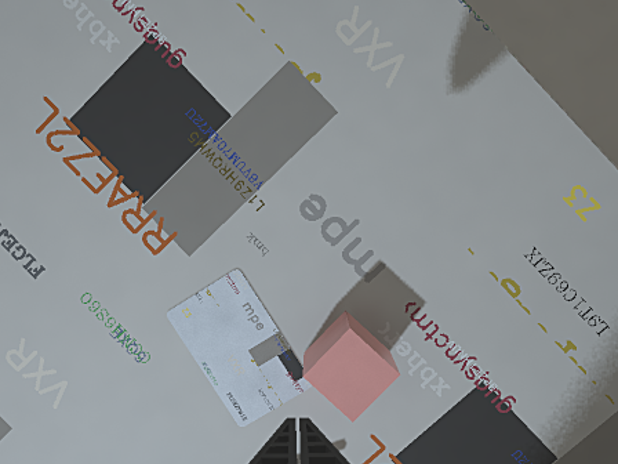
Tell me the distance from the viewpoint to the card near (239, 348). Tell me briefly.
The depth is 31.1 centimeters.
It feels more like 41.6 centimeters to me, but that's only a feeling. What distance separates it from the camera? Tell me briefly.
Roughly 31.1 centimeters from the viewpoint.
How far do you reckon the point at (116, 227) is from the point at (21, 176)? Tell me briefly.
approx 6.6 centimeters
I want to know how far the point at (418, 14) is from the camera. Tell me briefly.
It's about 29 centimeters away.
